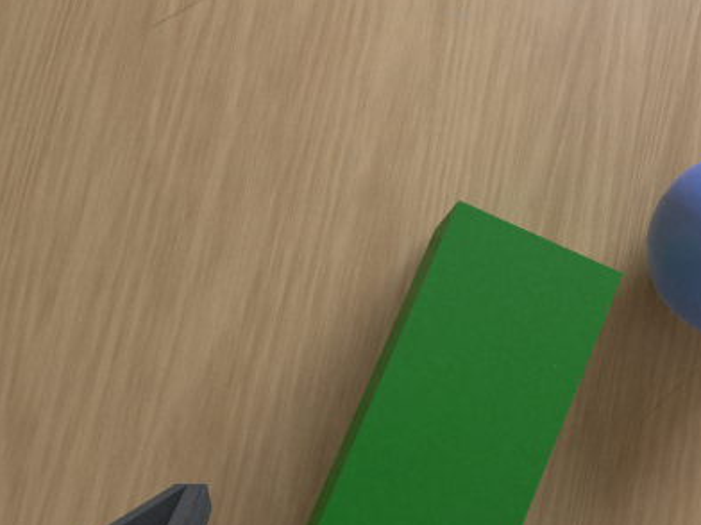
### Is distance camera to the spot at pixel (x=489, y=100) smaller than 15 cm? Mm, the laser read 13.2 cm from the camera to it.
yes

